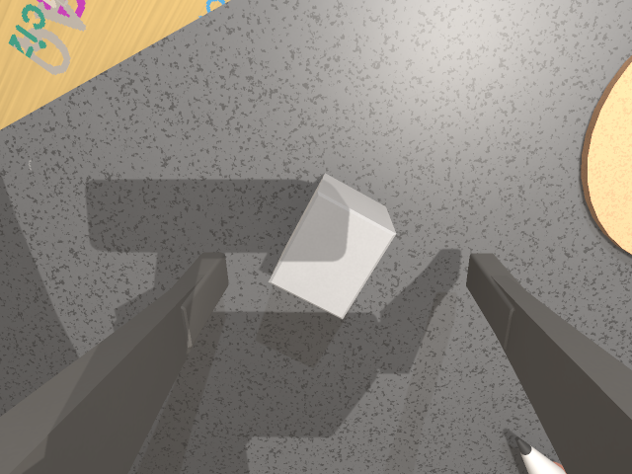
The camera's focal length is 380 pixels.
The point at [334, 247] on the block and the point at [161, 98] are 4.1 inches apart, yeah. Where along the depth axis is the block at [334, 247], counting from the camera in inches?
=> 5.5
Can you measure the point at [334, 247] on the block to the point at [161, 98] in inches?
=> 4.1
